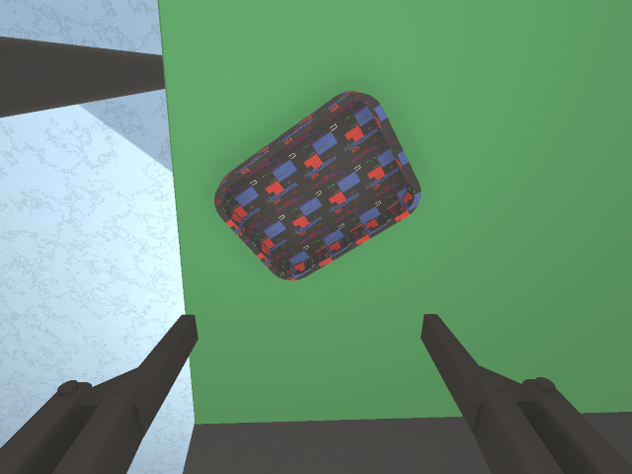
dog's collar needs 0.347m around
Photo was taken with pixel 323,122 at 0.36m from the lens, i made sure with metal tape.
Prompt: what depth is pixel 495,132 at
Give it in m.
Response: 0.393m

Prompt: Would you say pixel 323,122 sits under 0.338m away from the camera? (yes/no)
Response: no

